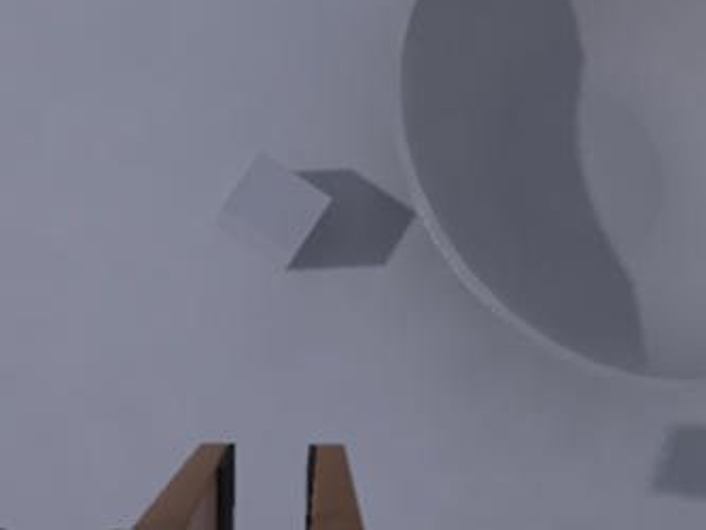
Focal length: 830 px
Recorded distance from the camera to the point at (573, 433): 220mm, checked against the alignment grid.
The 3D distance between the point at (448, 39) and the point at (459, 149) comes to 30mm.
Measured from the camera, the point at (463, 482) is 209mm away.
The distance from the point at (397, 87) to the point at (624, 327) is 87mm.
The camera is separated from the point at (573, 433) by 220mm.
